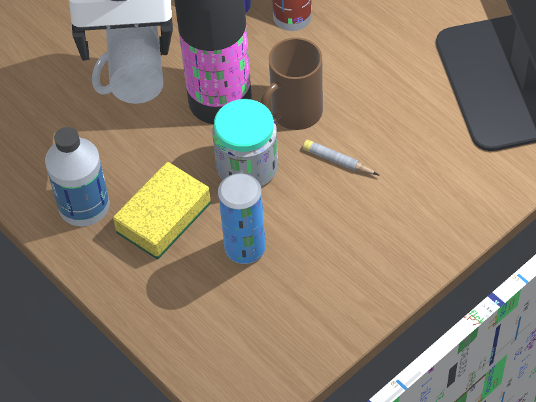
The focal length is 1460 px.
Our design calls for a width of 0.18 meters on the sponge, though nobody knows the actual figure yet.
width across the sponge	0.08 meters
